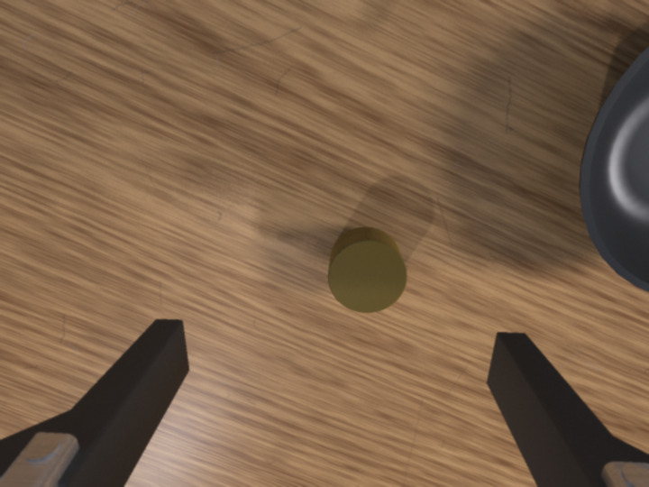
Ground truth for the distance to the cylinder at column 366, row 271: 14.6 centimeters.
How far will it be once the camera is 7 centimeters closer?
Going by the figure you gave, it's 7.6 centimeters.
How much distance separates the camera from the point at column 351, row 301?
Depth: 15 centimeters.
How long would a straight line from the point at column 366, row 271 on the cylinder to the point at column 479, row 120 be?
7 centimeters
